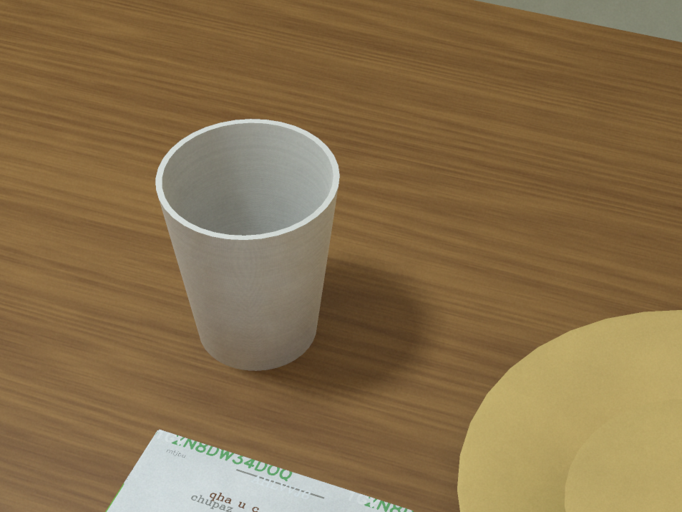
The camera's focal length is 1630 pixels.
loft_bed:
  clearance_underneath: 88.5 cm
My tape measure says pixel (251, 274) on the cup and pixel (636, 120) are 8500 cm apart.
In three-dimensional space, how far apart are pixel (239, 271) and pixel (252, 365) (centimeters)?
Just about 7.6 cm.
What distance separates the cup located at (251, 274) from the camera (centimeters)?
It's roughly 76.9 cm from the lens.
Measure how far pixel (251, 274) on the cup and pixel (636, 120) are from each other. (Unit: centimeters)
About 31 cm, going by the photo. Is 8500 cm a typo?
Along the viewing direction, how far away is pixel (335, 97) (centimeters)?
I'd say 99 cm.
